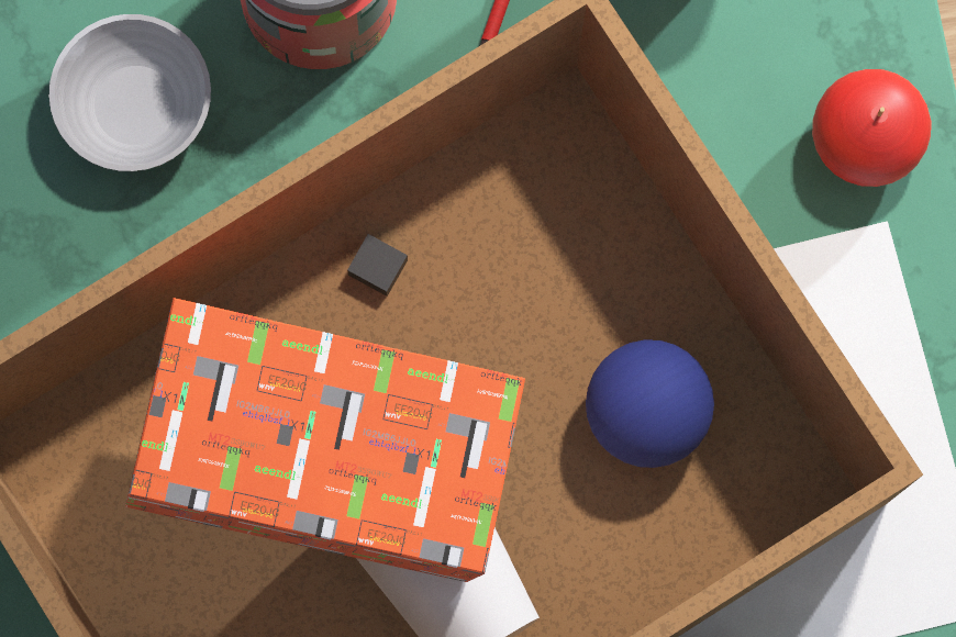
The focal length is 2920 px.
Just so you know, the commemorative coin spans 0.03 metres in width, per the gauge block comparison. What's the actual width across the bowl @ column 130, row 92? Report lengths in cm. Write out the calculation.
Distance from the camera ≈ 155.9 cm
Endpoints: (49, 92), (210, 92)
Span in pixels = 210 - 49 = 161 px
Real span = distance from the camera × span in pixels / focal length = 155.9 × 161 / 2920 = 8.6 cm
